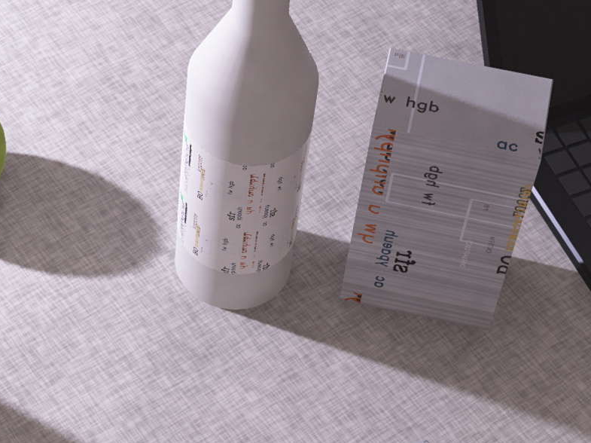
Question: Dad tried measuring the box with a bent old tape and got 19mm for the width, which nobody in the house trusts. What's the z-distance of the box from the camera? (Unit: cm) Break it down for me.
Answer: Actual span ≈ 9.7 cm
Edges: (364, 173), (526, 206)
Apparent span = √((526 − 364)² + (206 − 173)²) = 165 px
Focal length ≈ 1970 px
Distance = focal length × actual span ÷ apparent span = 1970 × 9.7 ÷ 165 = 115.8 cm
